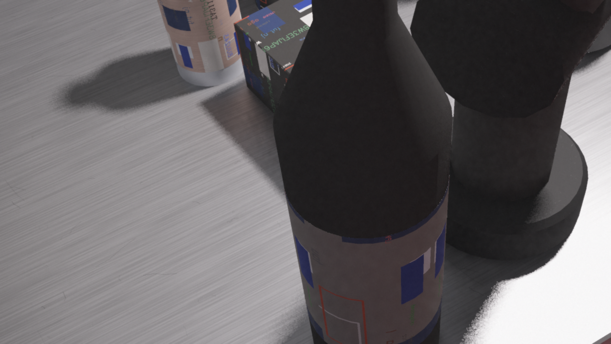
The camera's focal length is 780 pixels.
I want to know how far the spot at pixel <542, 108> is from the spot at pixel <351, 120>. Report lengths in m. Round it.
approximately 0.14 metres
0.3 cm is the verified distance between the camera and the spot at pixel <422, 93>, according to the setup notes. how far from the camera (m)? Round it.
It looks closer to 0.3 metres, so I'd double-check that 0.3 cm.
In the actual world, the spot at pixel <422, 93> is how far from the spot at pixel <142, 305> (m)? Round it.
approximately 0.27 metres
